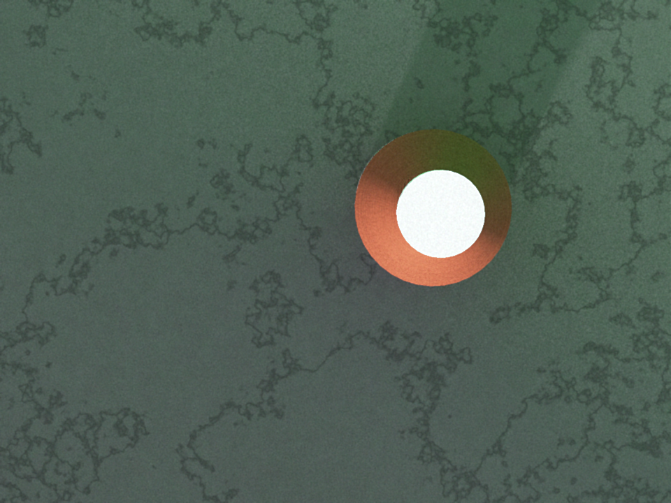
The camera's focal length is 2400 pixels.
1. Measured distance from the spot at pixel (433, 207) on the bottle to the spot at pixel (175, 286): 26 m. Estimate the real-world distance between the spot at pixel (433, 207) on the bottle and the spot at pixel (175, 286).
I think there's been a mix-up: it looks like 25.8 cm, not 26 m.
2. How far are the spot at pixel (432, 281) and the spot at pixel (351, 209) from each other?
I get 14.9 cm.
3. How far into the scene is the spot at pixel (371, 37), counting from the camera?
The camera is 105.1 cm from the spot at pixel (371, 37).
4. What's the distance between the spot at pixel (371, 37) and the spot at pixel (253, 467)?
Looks like 19.7 cm.
